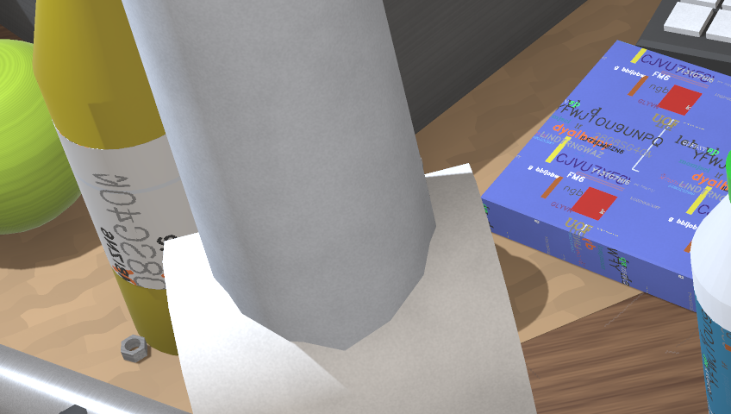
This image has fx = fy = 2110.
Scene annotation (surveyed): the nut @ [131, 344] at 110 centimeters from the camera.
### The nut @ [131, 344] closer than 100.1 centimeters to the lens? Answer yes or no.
No.

